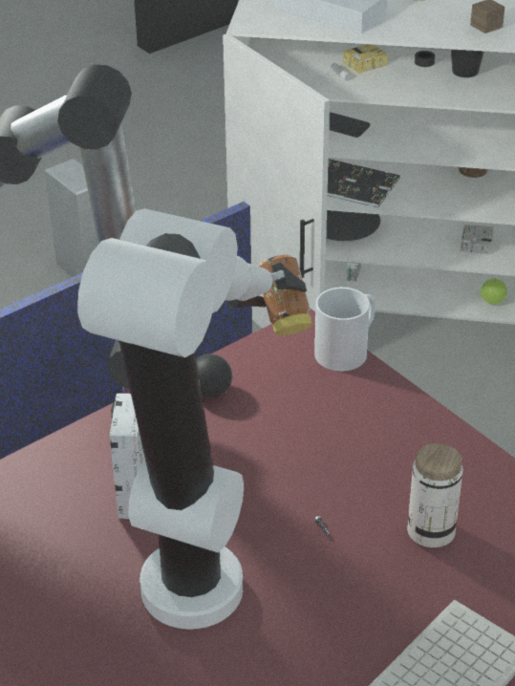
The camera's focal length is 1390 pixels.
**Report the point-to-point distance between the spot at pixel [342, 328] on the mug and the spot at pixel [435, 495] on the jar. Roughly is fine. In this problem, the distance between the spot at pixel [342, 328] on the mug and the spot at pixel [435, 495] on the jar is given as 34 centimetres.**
34 centimetres

